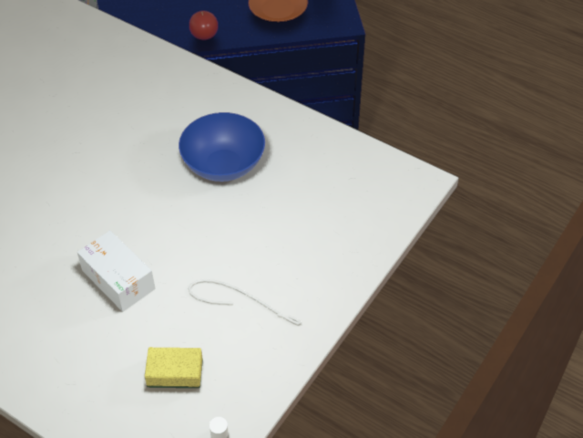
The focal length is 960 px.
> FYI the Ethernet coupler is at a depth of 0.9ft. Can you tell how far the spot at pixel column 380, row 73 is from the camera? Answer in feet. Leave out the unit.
10.9
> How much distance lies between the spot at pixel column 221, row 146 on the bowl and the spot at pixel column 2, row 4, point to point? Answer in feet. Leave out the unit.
2.3
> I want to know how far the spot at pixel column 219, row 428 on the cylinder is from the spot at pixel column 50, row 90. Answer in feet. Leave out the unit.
3
